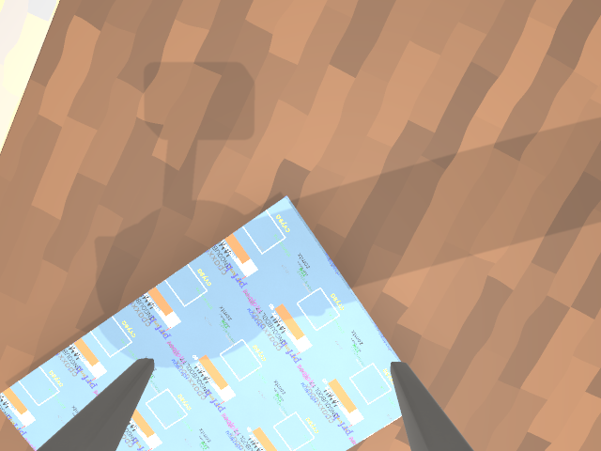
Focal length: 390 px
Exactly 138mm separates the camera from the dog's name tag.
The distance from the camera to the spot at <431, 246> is 265mm.
